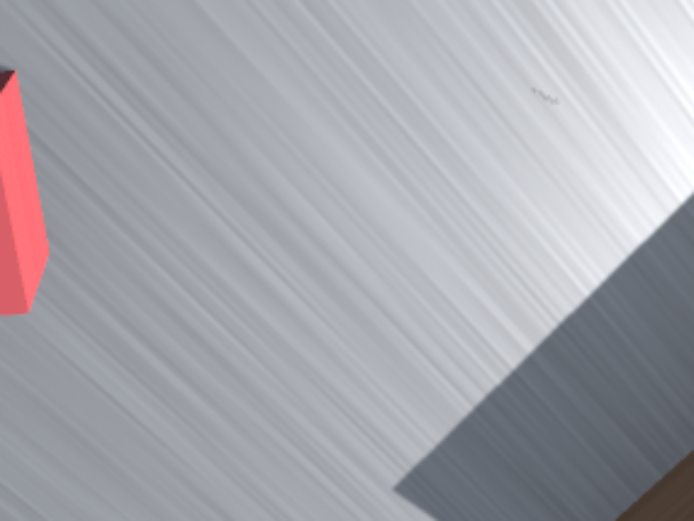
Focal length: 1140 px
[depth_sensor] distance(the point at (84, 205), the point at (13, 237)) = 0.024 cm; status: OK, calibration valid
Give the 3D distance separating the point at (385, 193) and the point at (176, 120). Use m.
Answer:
Straight line: 0.035 m.
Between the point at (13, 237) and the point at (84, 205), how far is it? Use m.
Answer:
About 0.024 m, going by the photo. Is 0.024 cm a typo?
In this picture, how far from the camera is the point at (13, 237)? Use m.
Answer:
Its depth is about 0.158 m.
